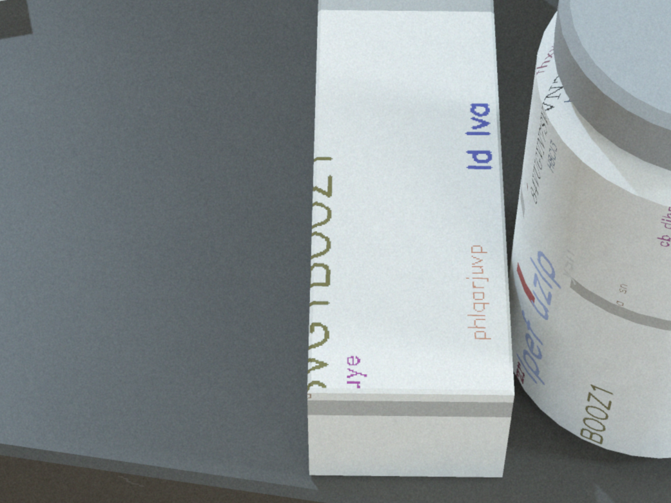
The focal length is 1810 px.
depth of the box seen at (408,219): 17 inches
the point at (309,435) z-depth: 16 inches
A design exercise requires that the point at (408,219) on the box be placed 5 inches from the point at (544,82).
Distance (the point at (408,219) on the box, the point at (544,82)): 3 inches
